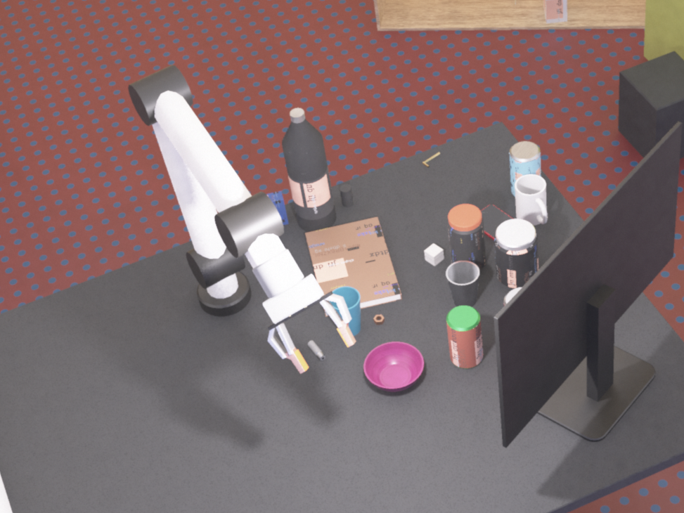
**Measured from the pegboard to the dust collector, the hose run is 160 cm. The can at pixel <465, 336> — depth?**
277 cm

